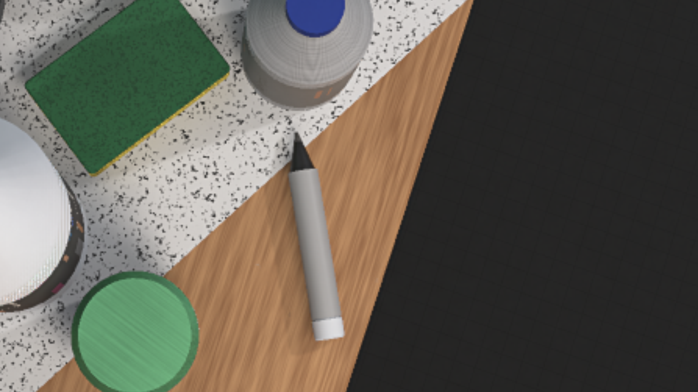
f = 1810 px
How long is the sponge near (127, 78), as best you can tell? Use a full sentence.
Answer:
The longest visible dimension of the sponge near (127, 78) is 0.1 m.
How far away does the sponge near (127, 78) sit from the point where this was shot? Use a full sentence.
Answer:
In camera coordinates, the sponge near (127, 78) has a depth of 1.049 m.
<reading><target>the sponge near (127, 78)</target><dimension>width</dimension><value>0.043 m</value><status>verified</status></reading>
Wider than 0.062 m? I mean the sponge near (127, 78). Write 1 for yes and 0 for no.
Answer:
0
